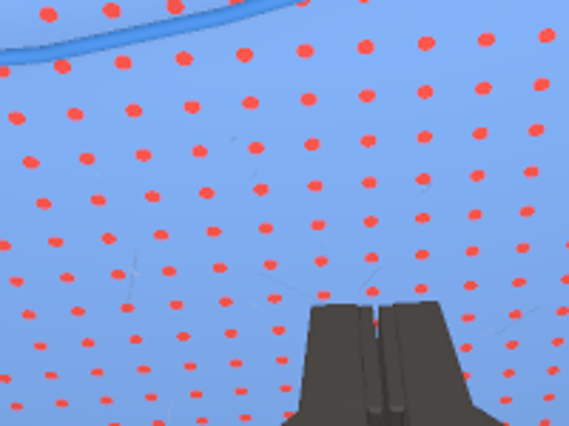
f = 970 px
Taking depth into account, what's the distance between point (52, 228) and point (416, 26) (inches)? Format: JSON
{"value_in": 3.4}

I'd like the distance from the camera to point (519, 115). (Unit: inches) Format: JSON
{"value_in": 7.1}

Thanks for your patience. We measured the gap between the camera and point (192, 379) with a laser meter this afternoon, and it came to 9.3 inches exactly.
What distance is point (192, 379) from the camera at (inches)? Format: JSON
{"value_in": 9.3}

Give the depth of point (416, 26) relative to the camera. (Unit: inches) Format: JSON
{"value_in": 6.6}

